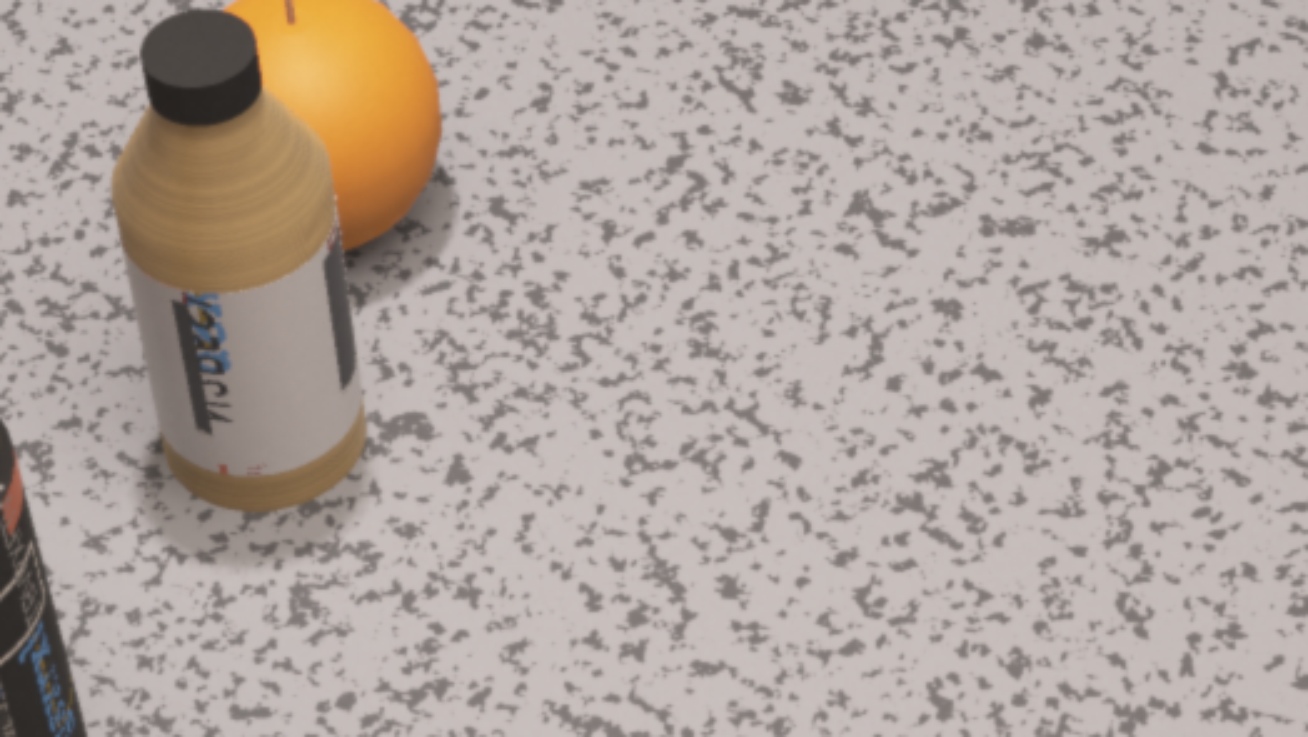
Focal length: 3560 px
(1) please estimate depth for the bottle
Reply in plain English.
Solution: The camera is separated from the bottle by 0.931 meters.
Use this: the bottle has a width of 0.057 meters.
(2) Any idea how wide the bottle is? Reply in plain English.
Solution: Width-wise, the bottle comes in at 0.057 meters.
